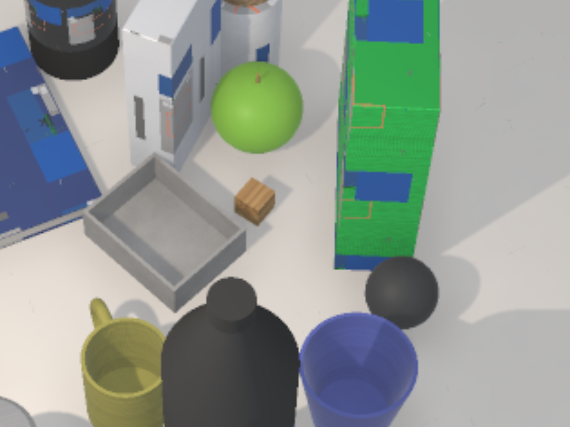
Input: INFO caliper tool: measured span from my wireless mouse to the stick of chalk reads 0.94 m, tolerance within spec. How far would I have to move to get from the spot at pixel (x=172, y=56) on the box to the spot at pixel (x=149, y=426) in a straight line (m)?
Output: approximately 0.27 m
